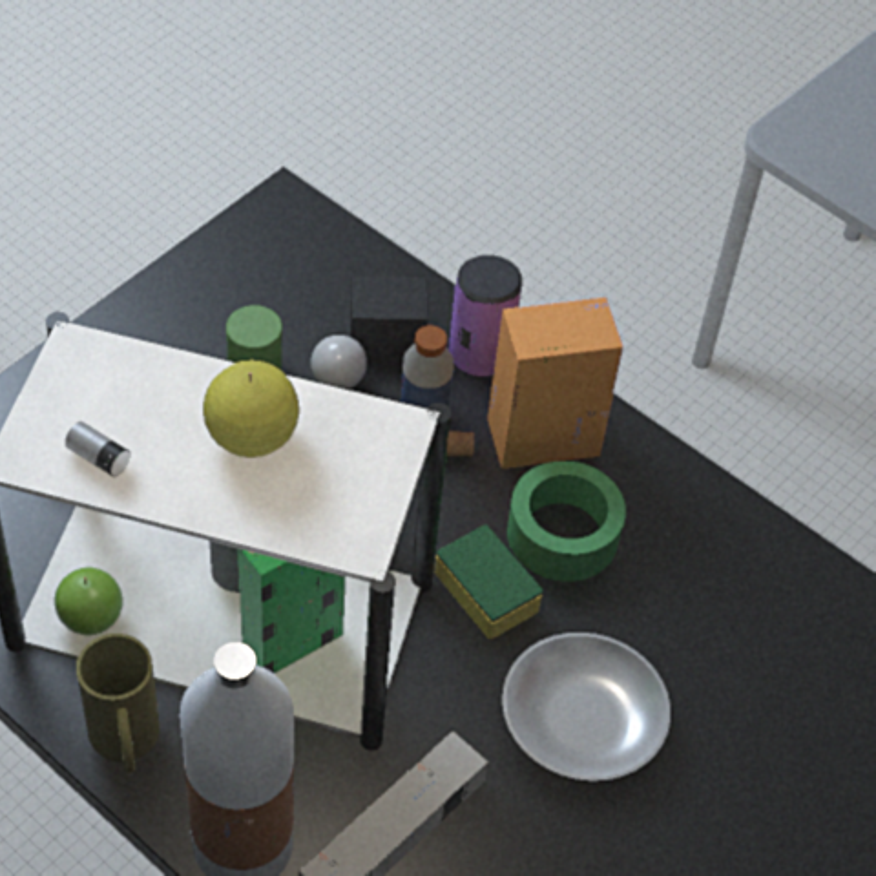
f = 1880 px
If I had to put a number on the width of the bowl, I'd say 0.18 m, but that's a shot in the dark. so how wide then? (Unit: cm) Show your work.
Depth ≈ 169.8 cm
Opposite edges: (504, 706), (668, 706)
Apparent size = 668 - 504 = 164 px
True size = depth * apparent size / focal length = 169.8 * 164 / 1880 = 14.8 cm
